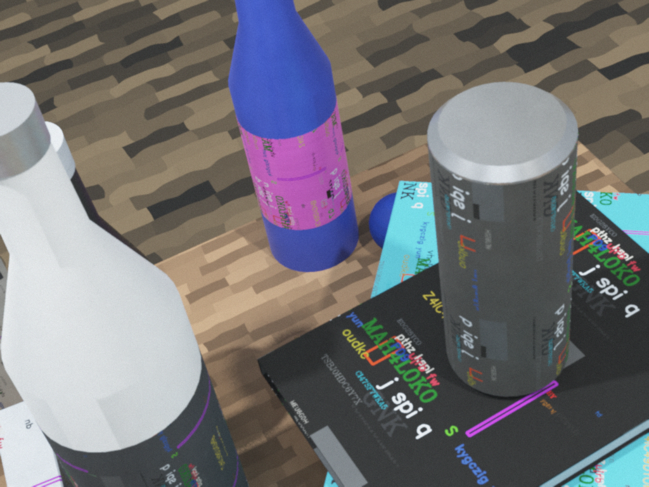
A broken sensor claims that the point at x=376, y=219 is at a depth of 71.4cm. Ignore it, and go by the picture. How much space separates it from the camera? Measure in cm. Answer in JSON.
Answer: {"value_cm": 68}
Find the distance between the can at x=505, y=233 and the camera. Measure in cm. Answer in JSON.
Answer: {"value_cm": 38.6}
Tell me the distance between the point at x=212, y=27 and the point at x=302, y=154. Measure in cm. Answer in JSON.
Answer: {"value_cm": 137.9}
